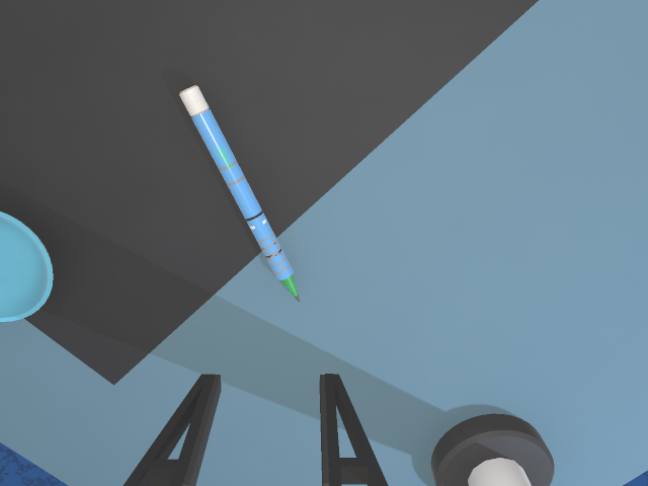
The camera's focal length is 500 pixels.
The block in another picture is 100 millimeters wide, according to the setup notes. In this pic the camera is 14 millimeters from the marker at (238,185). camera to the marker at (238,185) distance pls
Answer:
About 298 millimeters, going by the photo. Is 14 millimeters a typo?
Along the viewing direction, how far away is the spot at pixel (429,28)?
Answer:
around 279 millimeters
